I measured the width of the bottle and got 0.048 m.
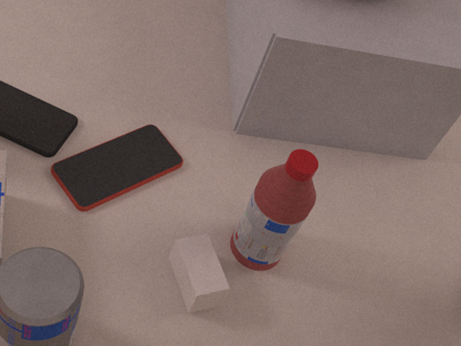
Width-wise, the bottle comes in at 0.048 m.
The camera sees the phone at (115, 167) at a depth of 0.666 m.
